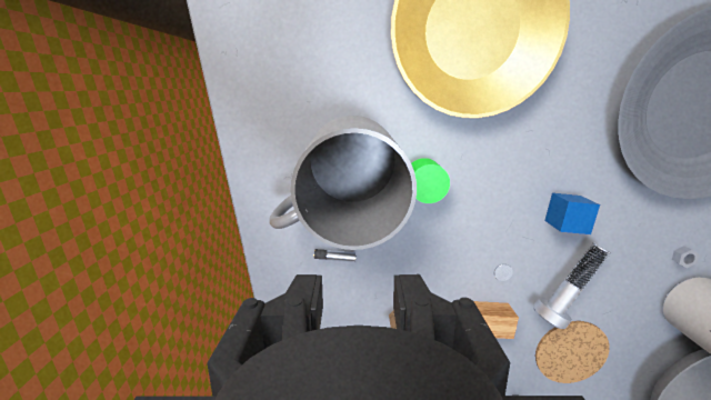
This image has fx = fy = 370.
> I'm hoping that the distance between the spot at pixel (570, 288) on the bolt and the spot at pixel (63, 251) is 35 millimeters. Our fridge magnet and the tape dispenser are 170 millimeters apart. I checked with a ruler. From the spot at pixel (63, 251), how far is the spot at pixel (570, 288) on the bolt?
About 514 millimeters apart.
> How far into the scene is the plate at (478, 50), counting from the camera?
About 344 millimeters from the camera.
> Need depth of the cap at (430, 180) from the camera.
The cap at (430, 180) sits about 351 millimeters away.
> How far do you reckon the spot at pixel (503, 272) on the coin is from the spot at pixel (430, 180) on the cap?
150 millimeters
